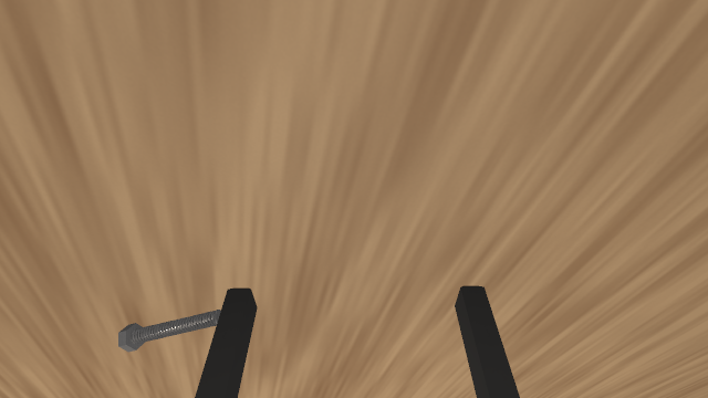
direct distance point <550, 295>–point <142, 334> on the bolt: 6.5 inches.
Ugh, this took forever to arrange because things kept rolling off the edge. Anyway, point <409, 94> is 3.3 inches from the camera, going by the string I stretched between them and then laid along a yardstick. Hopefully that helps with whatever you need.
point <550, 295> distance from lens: 5.8 inches.
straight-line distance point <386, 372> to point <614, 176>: 5.7 inches.
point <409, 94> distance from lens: 3.3 inches.
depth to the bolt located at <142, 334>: 5.7 inches.
